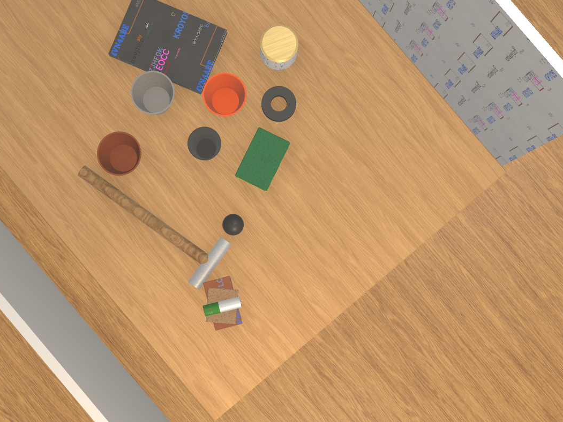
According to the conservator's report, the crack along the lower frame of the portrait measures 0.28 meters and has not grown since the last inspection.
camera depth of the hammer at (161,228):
2.98 meters
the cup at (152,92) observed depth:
3.02 meters
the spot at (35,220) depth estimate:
3.8 meters
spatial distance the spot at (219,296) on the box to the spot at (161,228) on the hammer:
0.23 meters
